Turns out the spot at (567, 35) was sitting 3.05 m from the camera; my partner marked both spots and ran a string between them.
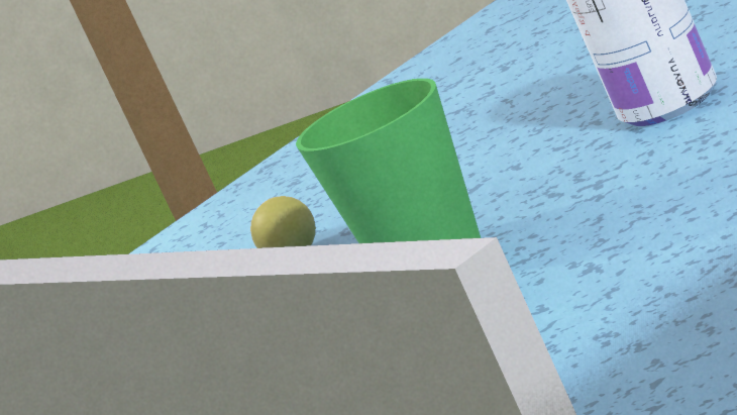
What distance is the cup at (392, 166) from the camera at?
That's 2.54 m.
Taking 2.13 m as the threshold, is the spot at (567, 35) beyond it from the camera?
yes
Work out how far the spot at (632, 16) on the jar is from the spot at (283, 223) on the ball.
Straight line: 0.33 m.
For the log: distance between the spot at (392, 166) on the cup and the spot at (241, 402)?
I get 0.94 m.
